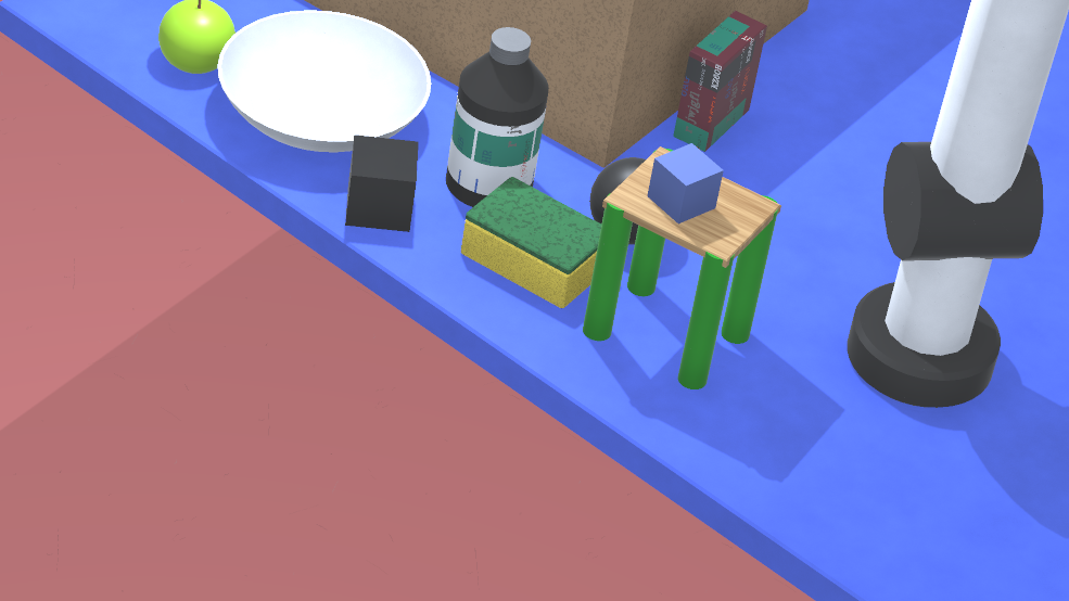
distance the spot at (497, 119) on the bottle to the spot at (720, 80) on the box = 0.2 m
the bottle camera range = 2.59 m
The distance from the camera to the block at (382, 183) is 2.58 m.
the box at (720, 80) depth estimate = 2.69 m
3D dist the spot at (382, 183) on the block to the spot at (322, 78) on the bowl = 0.18 m
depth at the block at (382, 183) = 2.58 m
